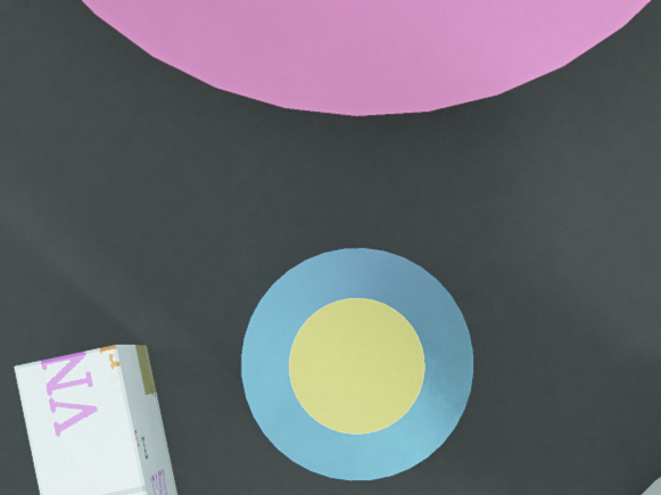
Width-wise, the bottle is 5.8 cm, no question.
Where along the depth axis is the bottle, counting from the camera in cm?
~42.4 cm
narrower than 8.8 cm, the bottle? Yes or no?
Yes
